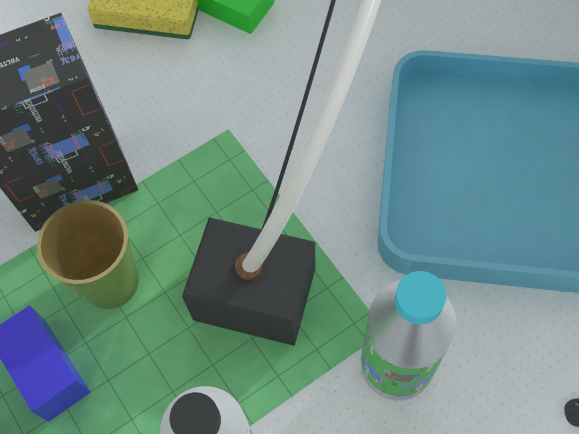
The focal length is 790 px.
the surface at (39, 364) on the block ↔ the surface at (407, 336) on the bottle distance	11.1 inches
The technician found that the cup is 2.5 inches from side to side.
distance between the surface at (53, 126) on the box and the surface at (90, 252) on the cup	4.7 inches
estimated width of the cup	2.5 inches
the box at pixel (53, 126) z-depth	21.9 inches
